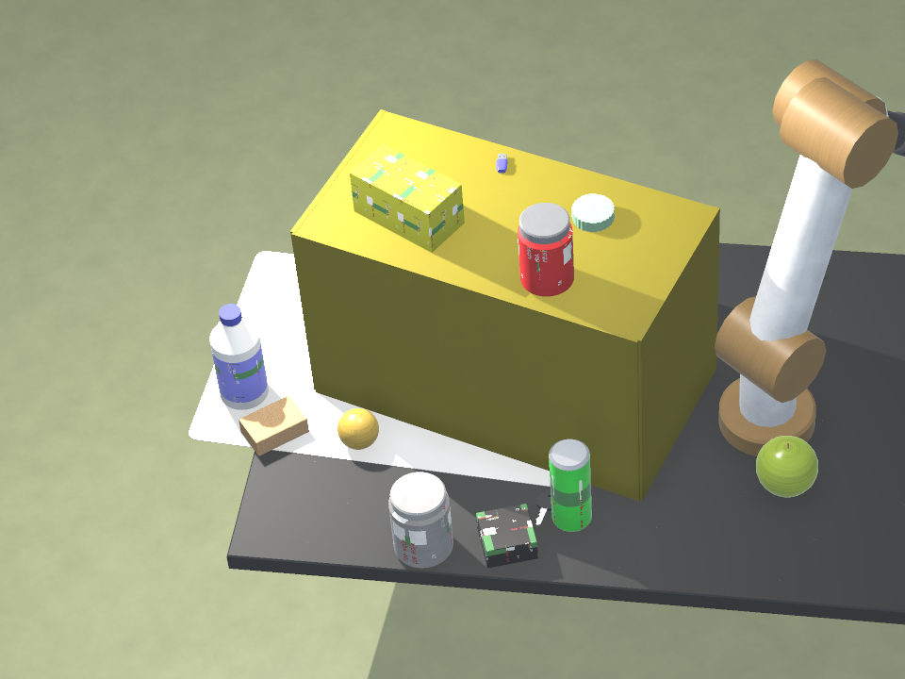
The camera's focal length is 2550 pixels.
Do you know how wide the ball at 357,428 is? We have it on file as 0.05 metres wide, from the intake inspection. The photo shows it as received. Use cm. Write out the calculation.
Physical span = 5.0 cm (from the question)
So the width is 5.0 cm.
